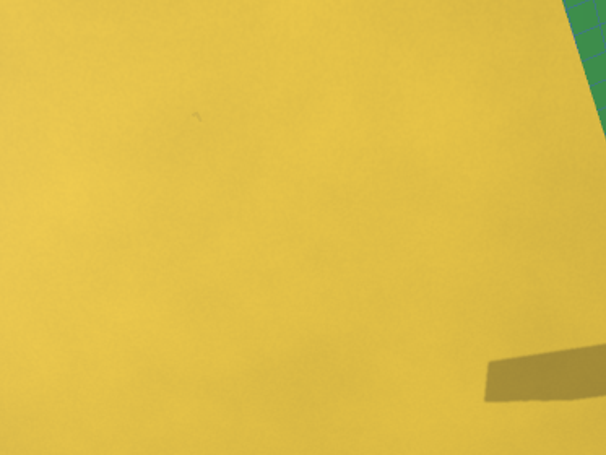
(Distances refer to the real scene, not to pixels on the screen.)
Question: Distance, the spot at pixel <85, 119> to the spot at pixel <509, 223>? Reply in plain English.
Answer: It's about 89 millimeters.

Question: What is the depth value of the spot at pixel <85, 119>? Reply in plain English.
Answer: Roughly 124 millimeters.

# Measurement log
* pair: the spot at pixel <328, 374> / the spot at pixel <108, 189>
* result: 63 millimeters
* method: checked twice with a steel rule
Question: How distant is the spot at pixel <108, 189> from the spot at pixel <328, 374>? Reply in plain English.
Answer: I get 63 millimeters.

